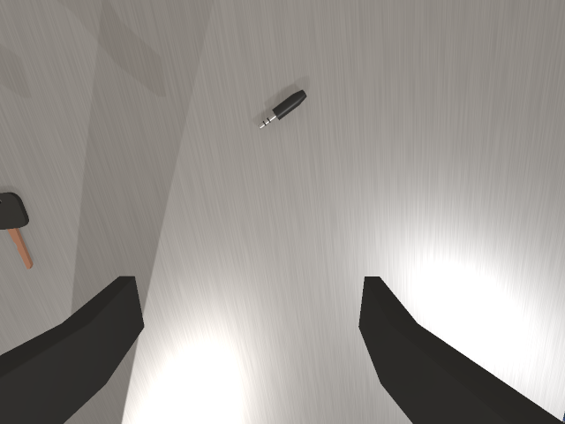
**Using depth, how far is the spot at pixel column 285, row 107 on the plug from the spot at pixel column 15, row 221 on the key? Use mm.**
214 millimetres

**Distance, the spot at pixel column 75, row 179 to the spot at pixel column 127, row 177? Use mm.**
37 millimetres

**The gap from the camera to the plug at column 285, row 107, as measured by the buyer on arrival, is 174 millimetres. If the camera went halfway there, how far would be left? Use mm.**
87 millimetres

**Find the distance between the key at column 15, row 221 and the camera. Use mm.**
195 millimetres

